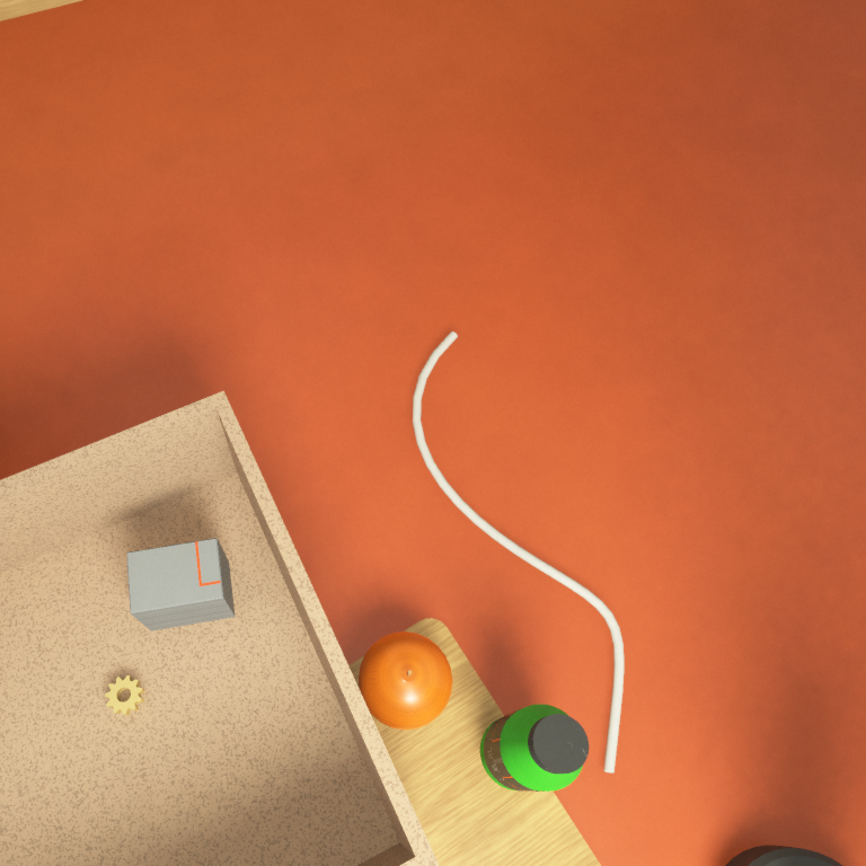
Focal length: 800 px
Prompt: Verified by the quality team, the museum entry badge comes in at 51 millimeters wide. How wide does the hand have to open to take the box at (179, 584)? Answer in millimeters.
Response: 66 millimeters

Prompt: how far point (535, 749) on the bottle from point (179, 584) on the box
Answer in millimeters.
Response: 239 millimeters

